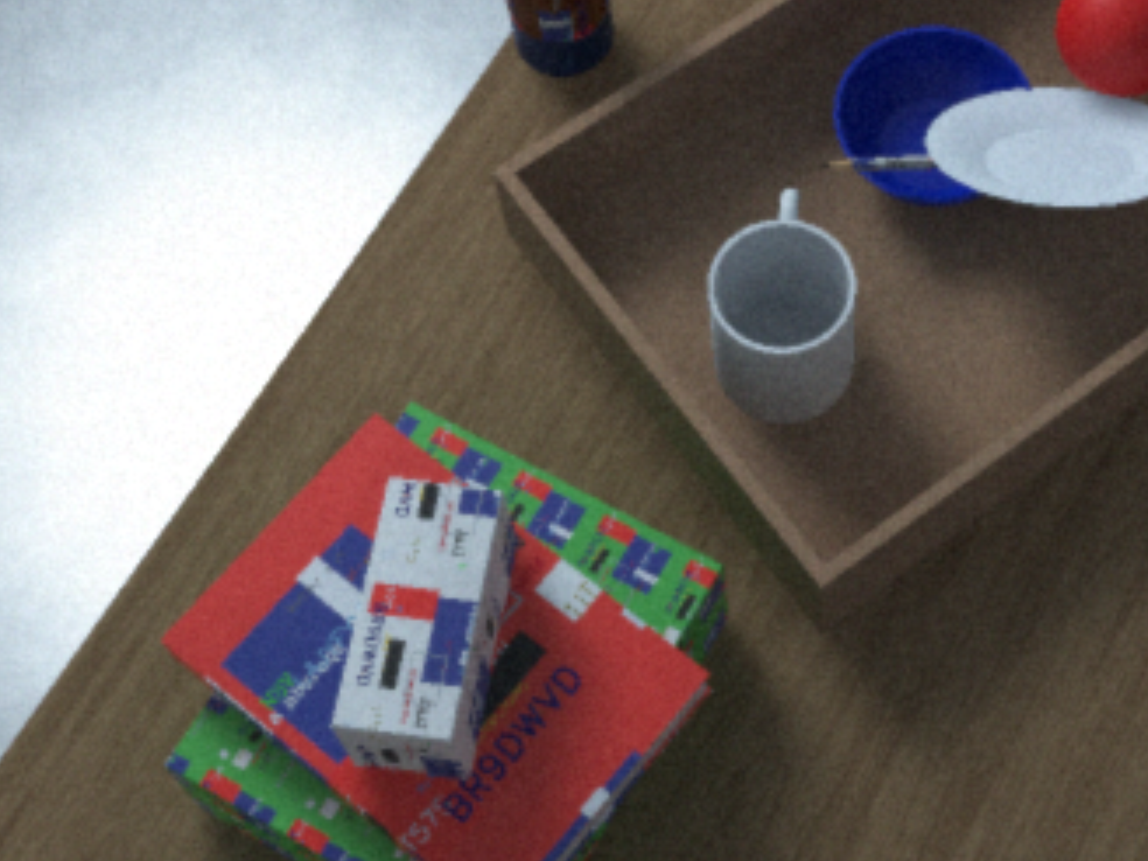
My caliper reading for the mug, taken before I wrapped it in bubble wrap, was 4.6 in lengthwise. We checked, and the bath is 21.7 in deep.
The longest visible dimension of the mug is 4.6 in.
